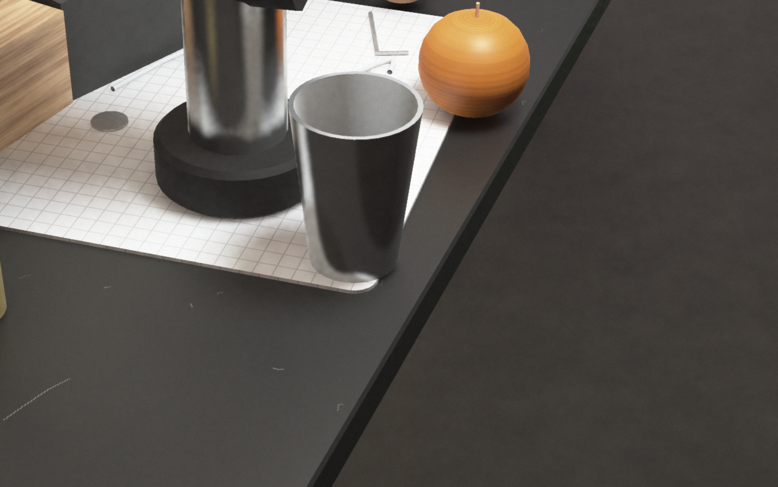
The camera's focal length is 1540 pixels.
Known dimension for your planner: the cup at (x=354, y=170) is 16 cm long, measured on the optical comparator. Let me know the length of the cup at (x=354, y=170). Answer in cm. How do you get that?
Actual size = 16.0 cm (your figure)
So the length is 16.0 cm.
